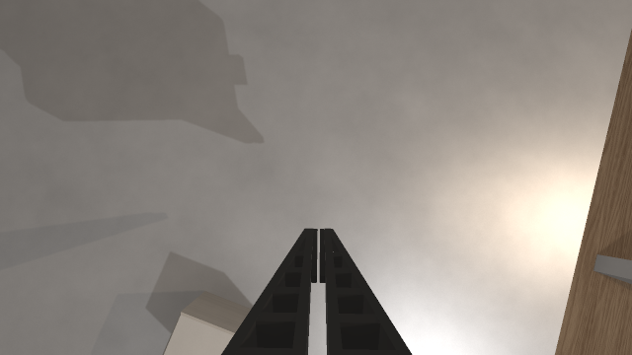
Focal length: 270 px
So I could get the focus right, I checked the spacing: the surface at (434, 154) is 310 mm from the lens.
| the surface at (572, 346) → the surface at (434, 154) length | 1883 mm |
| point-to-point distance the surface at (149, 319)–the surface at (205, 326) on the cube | 100 mm |
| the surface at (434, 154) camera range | 310 mm |
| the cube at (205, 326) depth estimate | 228 mm |
